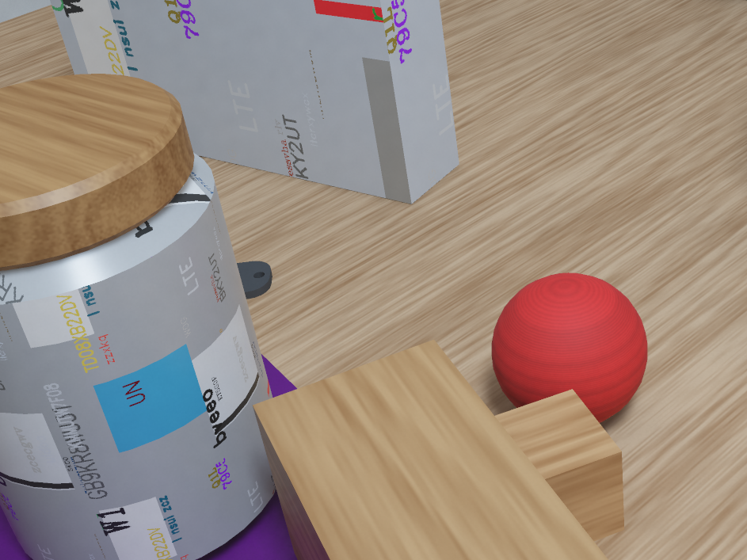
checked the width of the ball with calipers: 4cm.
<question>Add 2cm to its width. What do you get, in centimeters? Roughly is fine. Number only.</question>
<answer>6</answer>
